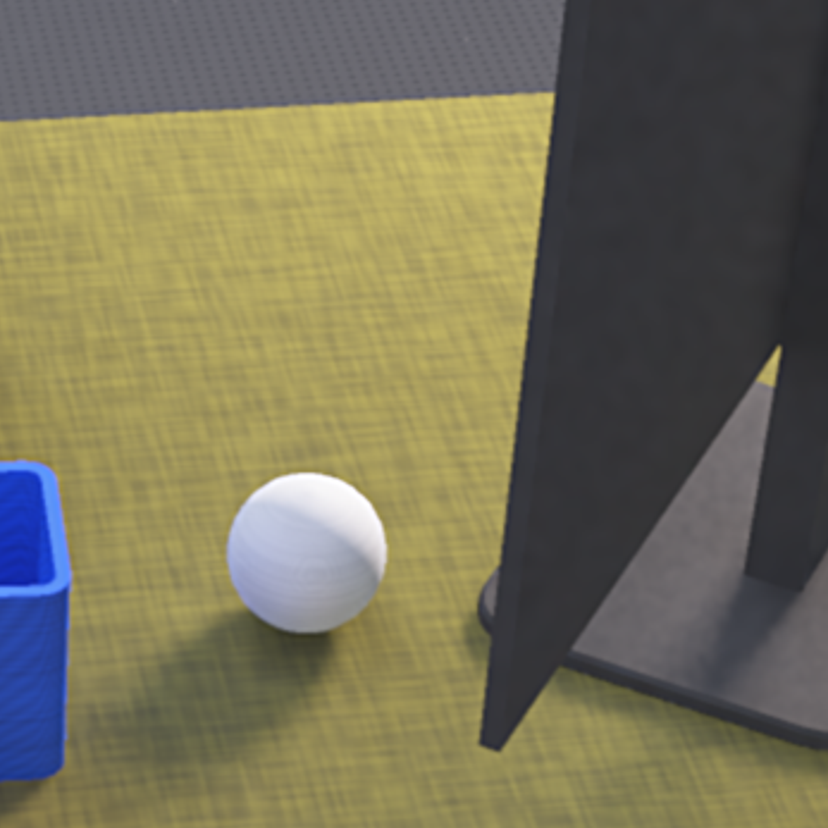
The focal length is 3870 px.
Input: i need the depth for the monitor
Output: ~1.4 metres
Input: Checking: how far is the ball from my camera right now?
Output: ~1.51 metres
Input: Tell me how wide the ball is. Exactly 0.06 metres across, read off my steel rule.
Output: 0.06 metres
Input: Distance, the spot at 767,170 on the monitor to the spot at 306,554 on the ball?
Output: ~0.23 metres
